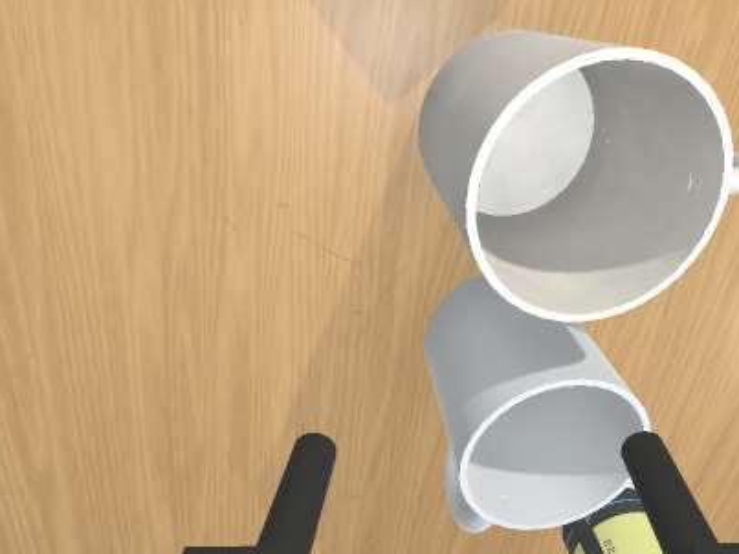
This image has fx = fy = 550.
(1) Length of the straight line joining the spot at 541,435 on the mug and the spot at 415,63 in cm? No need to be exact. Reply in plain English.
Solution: It's about 20 centimeters.
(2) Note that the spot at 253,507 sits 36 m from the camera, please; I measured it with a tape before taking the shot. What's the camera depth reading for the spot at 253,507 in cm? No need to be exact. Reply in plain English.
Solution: Roughly 36 centimeters. The 36 m figure must have the wrong number or unit.
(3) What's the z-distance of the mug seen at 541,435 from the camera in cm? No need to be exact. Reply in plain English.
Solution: That's 29 centimeters.
